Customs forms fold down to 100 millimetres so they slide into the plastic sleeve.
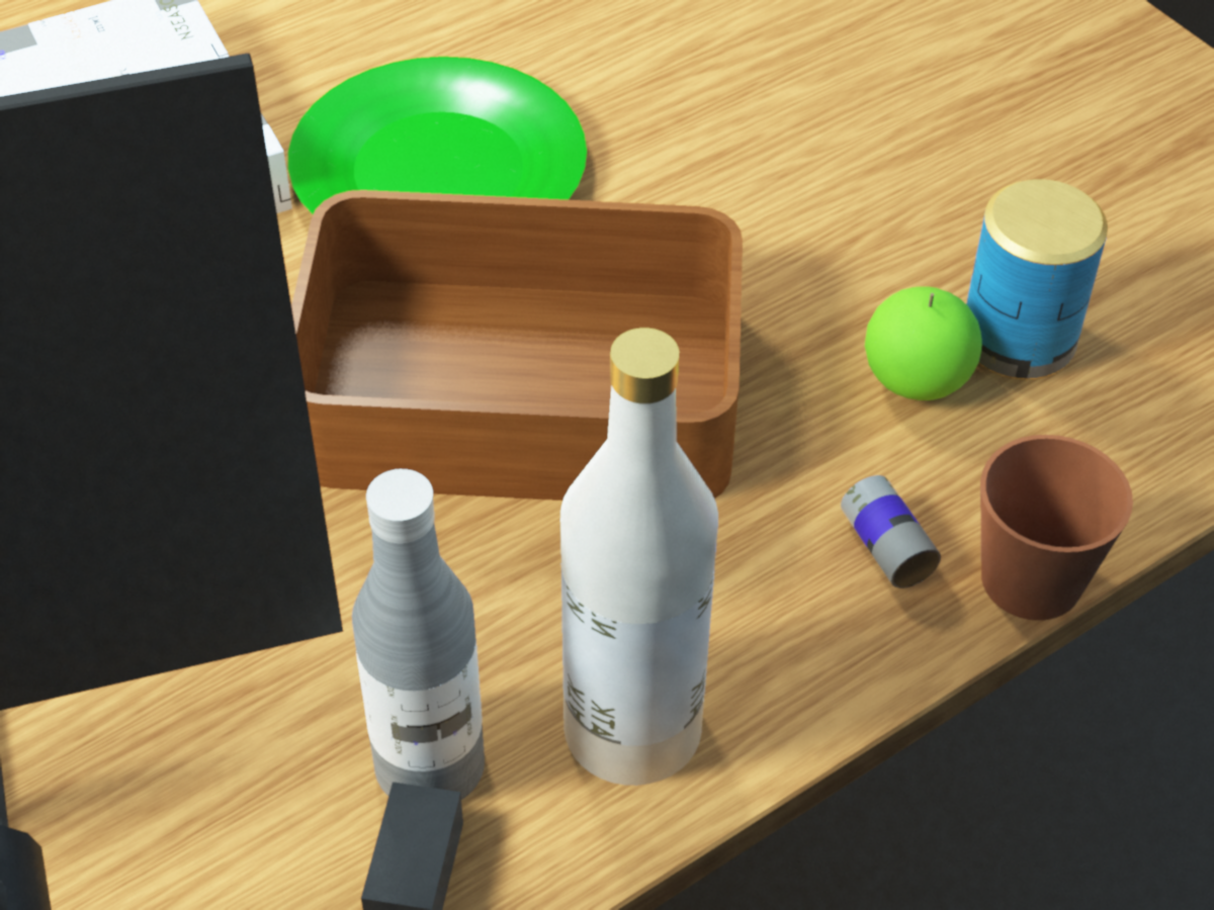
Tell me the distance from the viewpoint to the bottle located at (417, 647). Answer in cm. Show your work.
True size ≈ 5.8 cm
Edge pixels: (355, 640), (474, 630)
Size in pixels = sqrt((474 - 355)^2 + (640 - 630)^2) = 119 px
Focal length ≈ 2020 px
Depth = focal length * true size / size in pixels = 2020 * 5.8 / 119 = 98.5 cm
